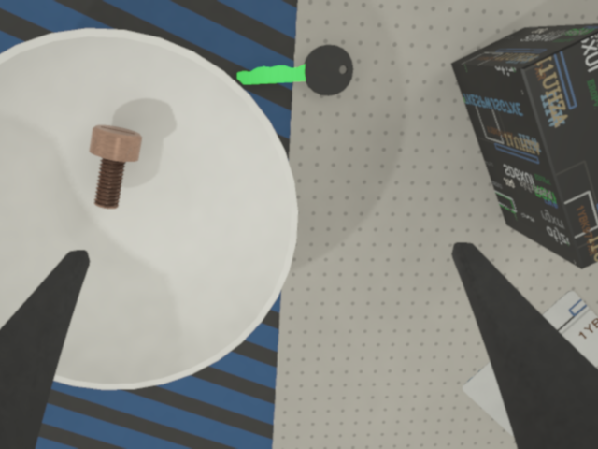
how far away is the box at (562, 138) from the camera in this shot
0.245 m
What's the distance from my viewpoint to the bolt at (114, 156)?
0.258 m
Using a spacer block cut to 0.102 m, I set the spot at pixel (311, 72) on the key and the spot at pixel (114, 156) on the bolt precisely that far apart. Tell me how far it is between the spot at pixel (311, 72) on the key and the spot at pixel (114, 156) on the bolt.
0.102 m
